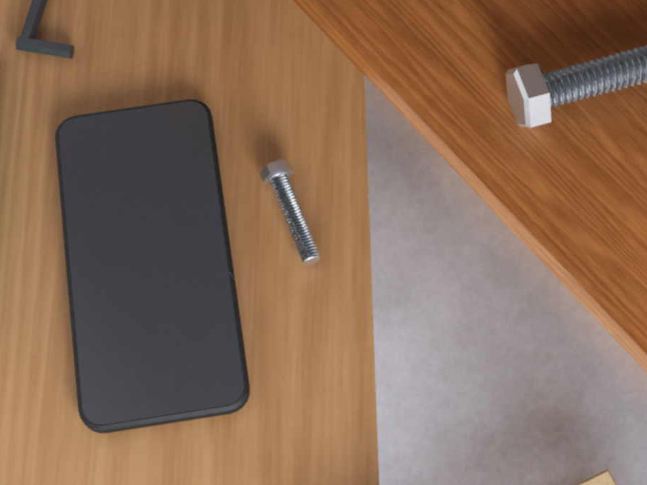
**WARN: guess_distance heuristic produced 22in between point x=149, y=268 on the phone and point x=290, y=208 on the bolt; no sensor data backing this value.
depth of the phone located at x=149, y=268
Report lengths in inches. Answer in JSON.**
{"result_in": 21.2}

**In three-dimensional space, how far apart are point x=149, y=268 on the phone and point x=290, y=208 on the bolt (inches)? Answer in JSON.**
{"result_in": 2.5}

